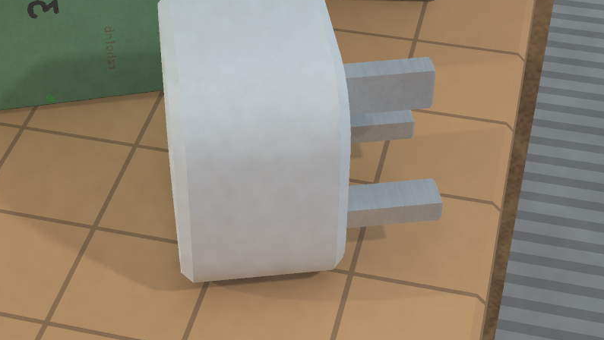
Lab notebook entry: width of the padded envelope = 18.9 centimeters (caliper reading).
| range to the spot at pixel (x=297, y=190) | 19.8 centimeters |
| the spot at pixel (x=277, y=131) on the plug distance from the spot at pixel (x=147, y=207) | 5.1 centimeters |
